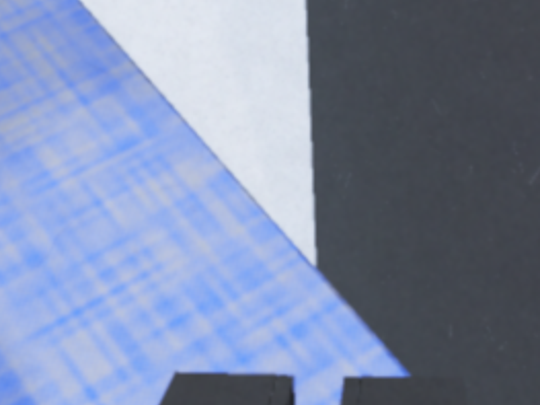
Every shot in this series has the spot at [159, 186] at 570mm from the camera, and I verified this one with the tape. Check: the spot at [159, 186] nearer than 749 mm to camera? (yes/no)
Yes
